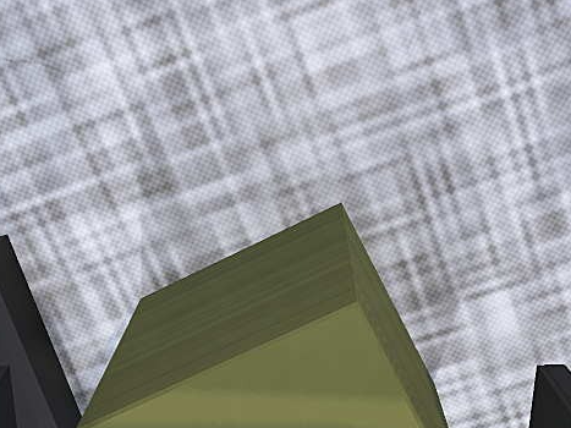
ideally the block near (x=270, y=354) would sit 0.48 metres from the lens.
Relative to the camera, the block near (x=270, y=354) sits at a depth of 0.12 metres.
